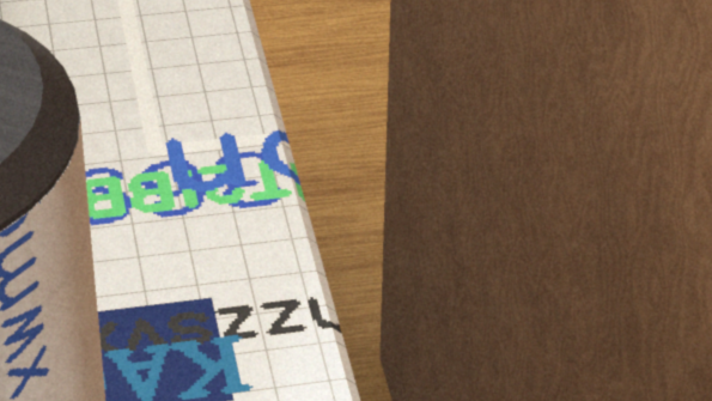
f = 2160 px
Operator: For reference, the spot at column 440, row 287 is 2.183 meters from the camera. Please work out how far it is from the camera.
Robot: 2.183 meters
